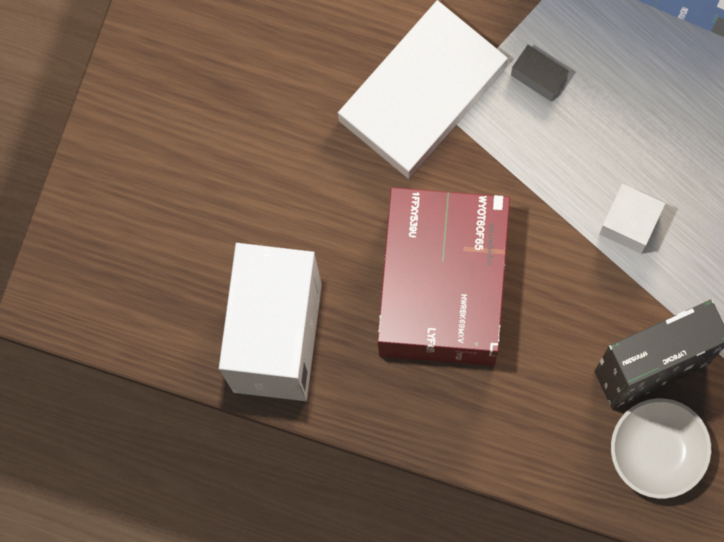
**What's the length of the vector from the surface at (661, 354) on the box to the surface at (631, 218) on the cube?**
about 18 cm

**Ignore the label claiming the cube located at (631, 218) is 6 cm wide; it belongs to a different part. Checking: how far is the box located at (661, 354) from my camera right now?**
about 184 cm

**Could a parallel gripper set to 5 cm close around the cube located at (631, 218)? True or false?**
true

